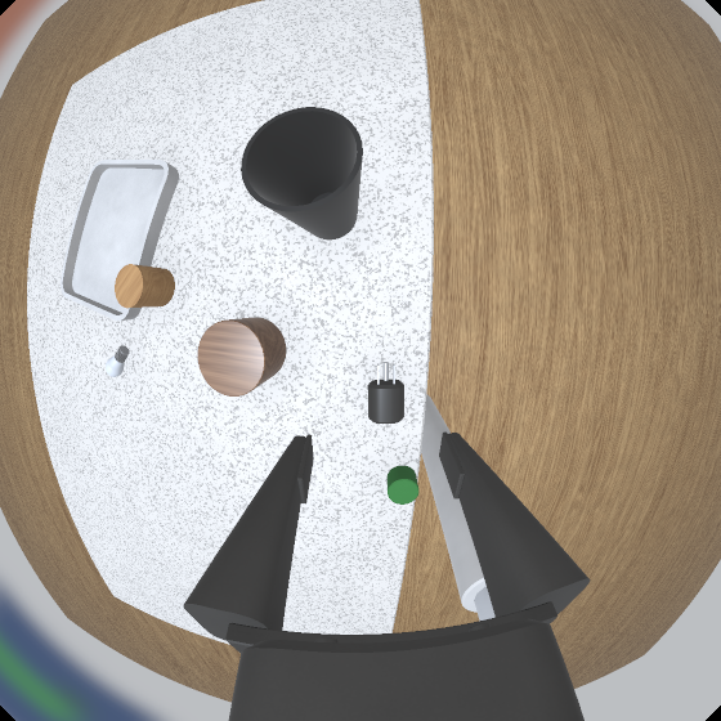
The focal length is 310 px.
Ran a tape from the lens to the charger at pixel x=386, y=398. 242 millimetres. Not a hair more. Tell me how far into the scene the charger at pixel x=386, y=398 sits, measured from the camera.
In camera coordinates, the charger at pixel x=386, y=398 has a depth of 242 millimetres.
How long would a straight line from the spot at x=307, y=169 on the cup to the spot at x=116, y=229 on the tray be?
The direct distance between the spot at x=307, y=169 on the cup and the spot at x=116, y=229 on the tray works out to 243 millimetres.
